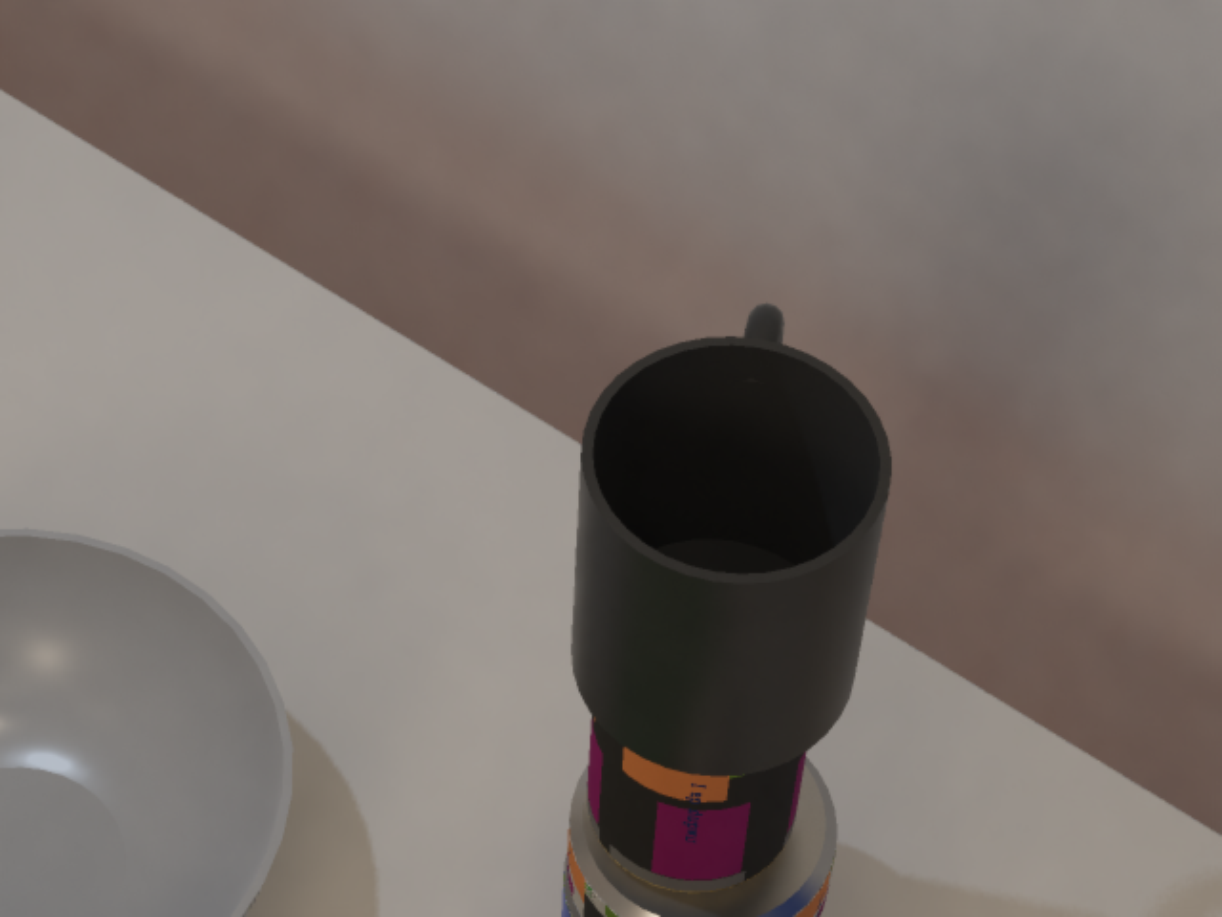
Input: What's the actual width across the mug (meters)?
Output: 0.08 metres
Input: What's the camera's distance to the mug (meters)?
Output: 0.86 metres
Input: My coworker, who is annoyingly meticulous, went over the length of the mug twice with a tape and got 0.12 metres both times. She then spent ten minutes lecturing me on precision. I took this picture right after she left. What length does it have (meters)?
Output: 0.12 metres
